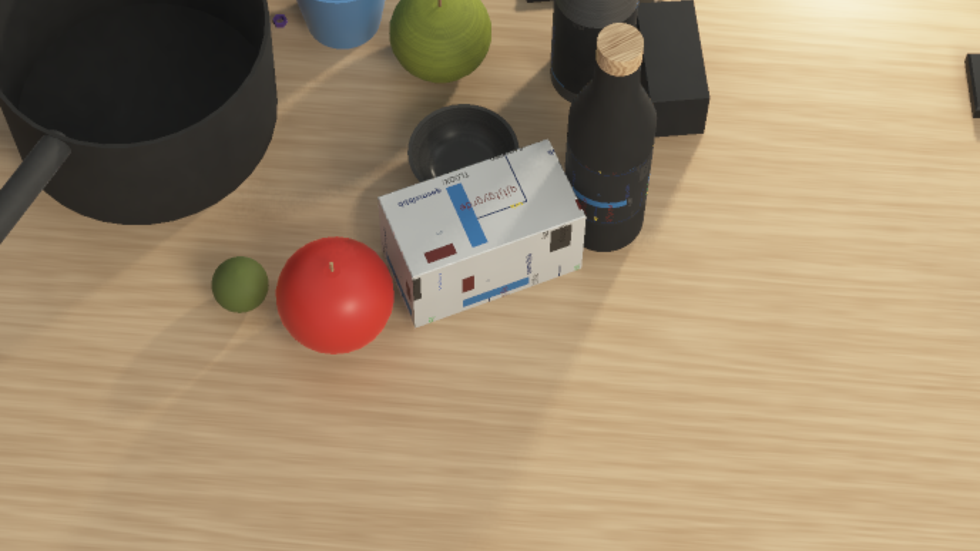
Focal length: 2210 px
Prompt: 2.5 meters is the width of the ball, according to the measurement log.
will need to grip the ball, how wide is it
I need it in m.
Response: 2.5 meters can't be right. It looks like about 0.04 meters.

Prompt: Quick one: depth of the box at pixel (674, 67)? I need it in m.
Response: The box at pixel (674, 67) sits about 1.62 meters away.

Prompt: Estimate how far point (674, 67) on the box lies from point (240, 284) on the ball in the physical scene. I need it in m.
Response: Roughly 0.35 meters.

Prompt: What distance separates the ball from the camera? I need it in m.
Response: Depth: 1.53 meters.

